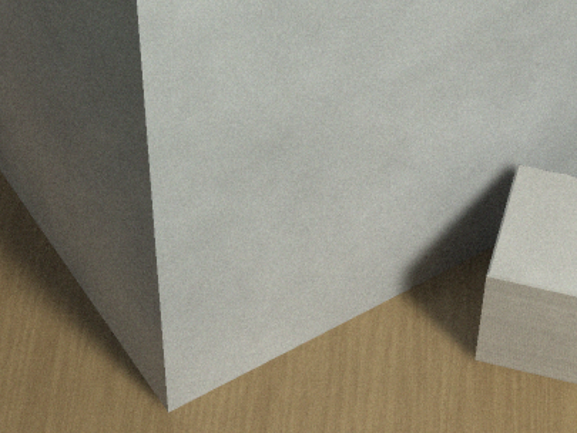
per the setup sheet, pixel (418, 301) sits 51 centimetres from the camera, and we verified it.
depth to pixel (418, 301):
51 centimetres.
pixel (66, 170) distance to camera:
47.6 centimetres.
